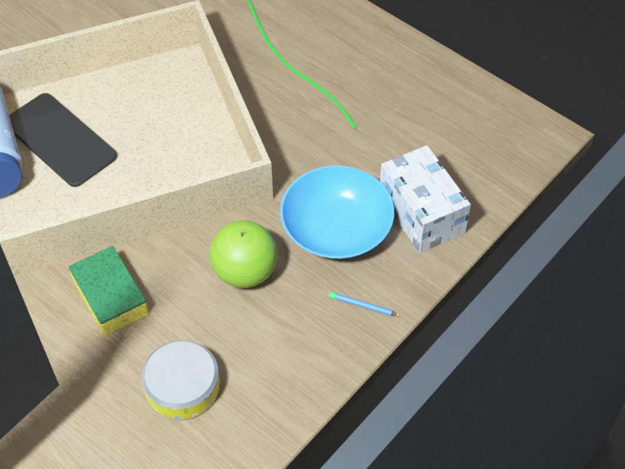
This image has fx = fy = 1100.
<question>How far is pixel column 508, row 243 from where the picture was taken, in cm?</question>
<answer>220.1cm</answer>
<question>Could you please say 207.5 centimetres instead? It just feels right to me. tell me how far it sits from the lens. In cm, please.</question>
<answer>220.1cm</answer>
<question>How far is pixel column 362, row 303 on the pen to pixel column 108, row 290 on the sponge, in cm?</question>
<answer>29.7cm</answer>
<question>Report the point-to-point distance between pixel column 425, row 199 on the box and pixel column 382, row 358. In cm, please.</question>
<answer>20cm</answer>
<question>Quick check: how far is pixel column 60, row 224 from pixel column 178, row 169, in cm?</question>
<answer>19.7cm</answer>
